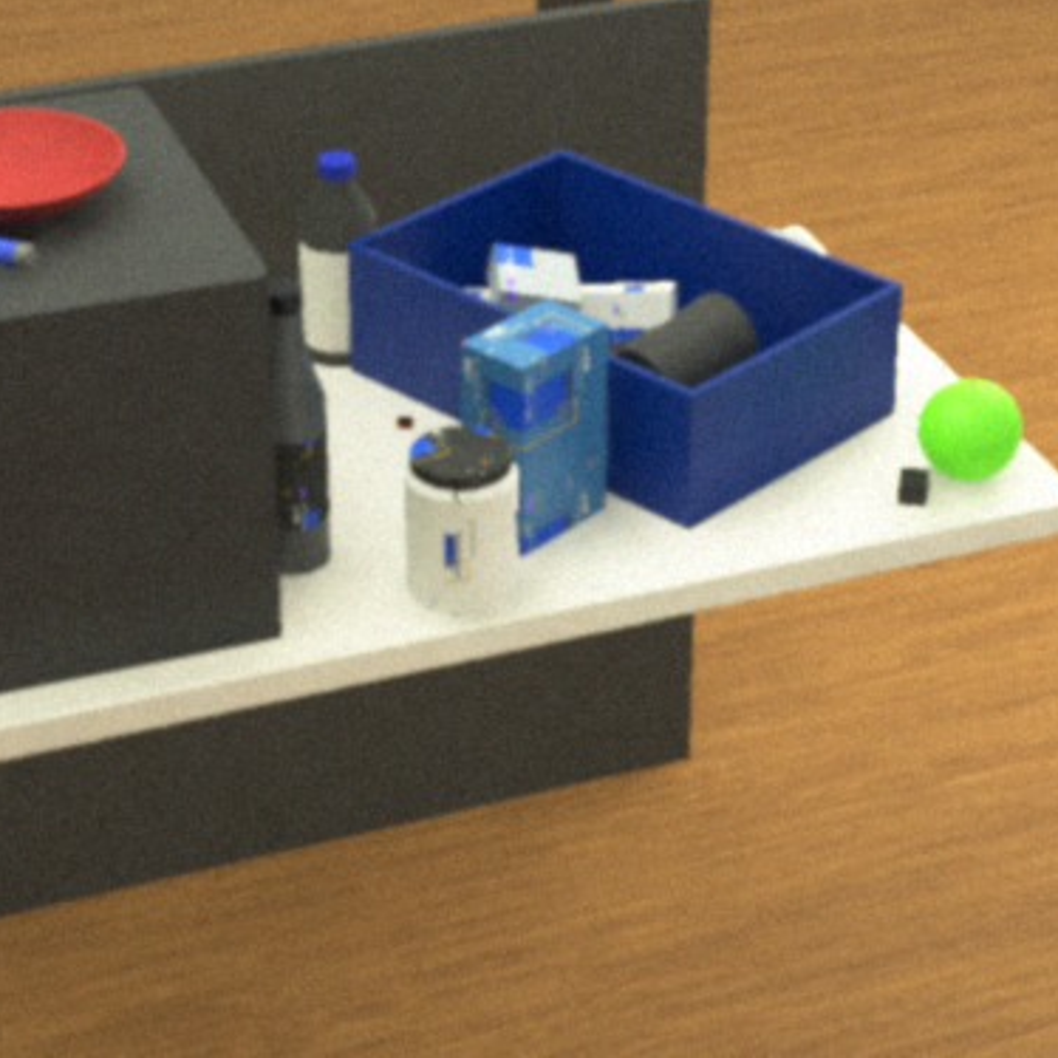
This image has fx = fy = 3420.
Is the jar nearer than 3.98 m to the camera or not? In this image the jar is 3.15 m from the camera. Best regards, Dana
Yes
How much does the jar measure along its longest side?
0.18 m
